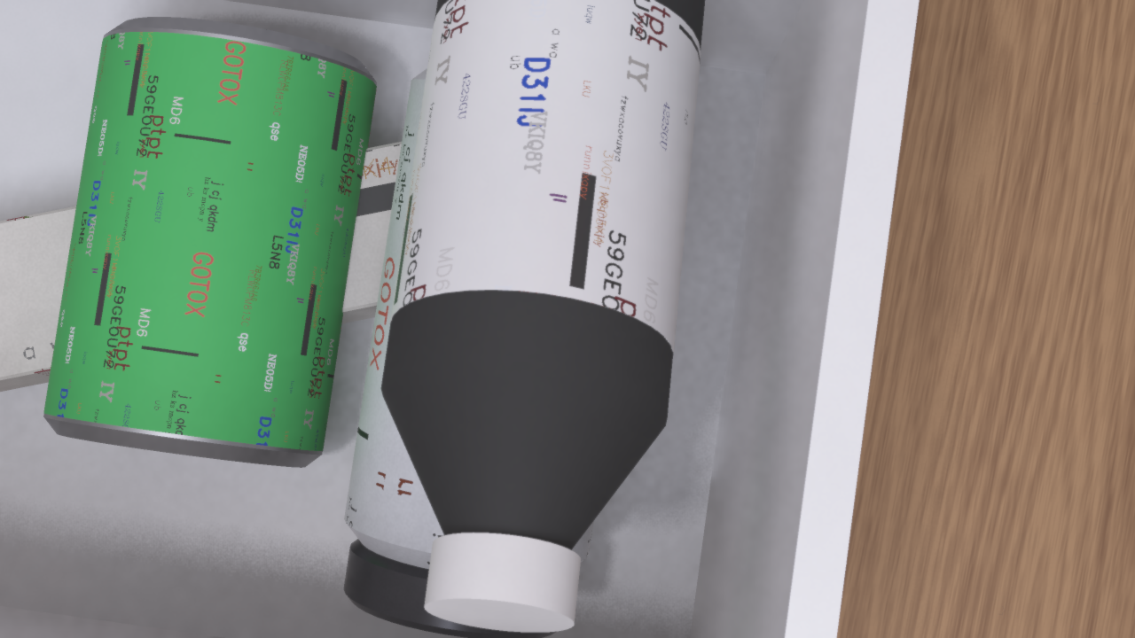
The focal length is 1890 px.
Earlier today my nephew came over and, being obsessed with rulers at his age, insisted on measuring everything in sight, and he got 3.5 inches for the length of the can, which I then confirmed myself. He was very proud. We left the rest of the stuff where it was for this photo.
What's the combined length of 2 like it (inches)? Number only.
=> 7
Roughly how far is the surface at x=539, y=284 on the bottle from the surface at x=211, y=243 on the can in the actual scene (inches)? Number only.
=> 4.3
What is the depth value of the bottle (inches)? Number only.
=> 11.8
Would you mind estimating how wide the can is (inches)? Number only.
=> 2.3
